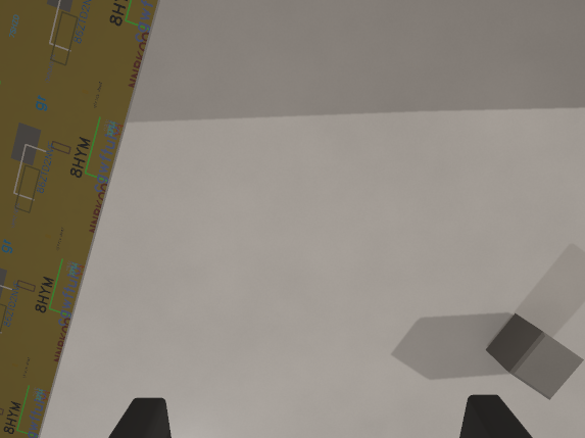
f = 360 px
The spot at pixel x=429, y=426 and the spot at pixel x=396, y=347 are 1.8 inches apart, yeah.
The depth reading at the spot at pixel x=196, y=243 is 6.7 inches.
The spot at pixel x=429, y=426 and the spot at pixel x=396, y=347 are 1.8 inches apart.
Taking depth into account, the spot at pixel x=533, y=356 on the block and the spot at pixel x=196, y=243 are 6.1 inches apart.
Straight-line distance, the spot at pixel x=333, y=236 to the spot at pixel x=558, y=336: 4.7 inches.
